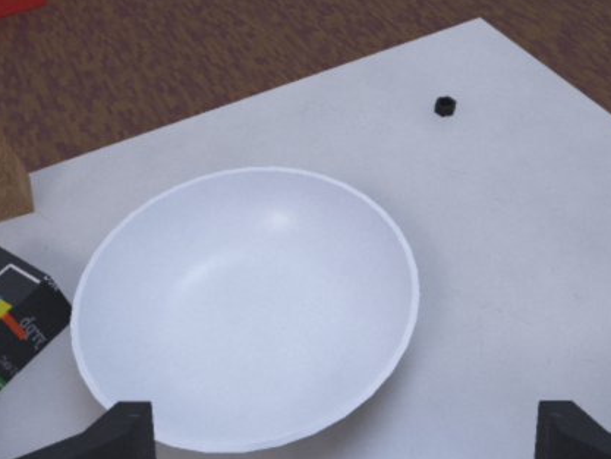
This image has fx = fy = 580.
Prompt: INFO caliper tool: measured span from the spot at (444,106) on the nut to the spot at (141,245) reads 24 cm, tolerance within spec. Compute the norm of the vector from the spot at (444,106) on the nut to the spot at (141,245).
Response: 24 cm

